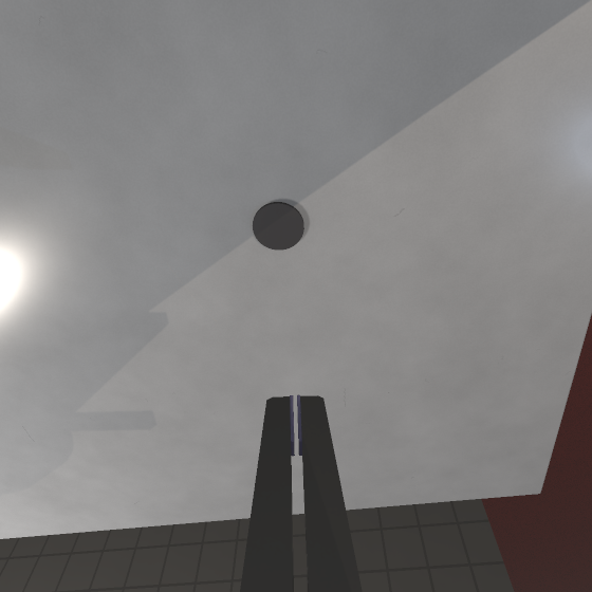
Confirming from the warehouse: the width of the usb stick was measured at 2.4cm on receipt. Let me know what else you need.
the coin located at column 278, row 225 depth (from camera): 20.5cm
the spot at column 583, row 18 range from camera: 15.7cm
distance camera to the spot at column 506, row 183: 19.4cm
